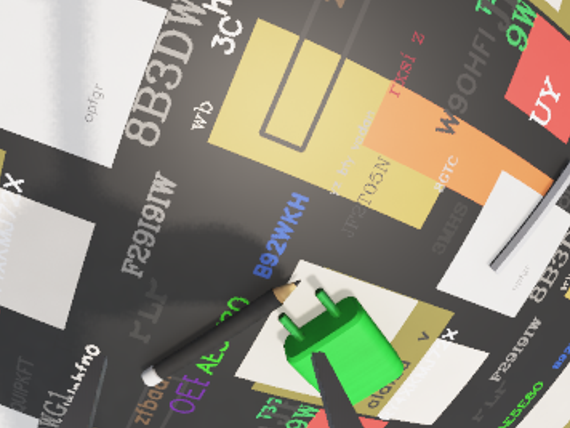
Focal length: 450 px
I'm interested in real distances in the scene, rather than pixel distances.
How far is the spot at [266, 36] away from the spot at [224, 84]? 23 mm
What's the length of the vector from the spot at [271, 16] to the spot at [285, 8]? 6 mm
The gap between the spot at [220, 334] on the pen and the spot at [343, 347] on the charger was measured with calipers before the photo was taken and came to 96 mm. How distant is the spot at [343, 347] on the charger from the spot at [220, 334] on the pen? 96 mm
